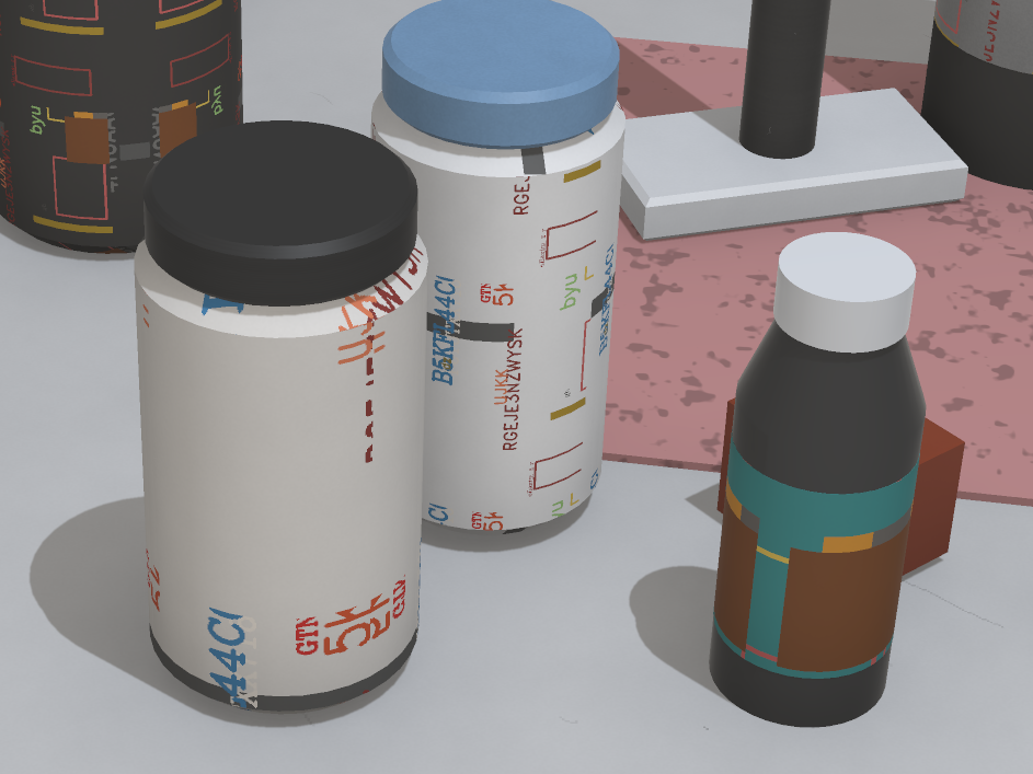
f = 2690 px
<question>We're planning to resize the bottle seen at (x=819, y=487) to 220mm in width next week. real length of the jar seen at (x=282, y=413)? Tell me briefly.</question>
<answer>Around 138mm long.</answer>
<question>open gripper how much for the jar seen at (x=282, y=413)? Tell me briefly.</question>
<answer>64mm, roughly.</answer>
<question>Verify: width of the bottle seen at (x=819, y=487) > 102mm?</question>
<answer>no</answer>
